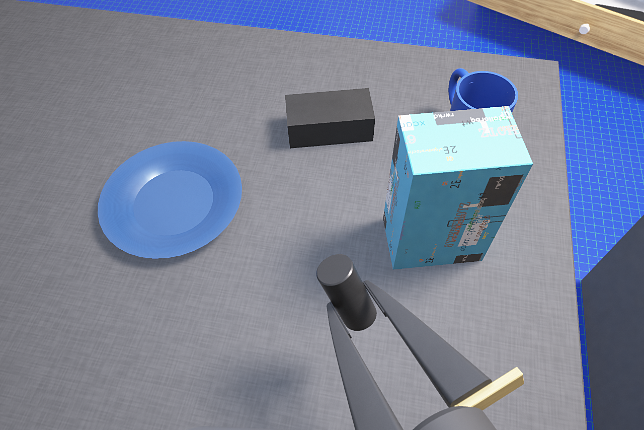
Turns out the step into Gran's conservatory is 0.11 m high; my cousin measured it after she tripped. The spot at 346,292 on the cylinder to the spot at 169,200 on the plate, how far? 0.308 m
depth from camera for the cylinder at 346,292 0.366 m
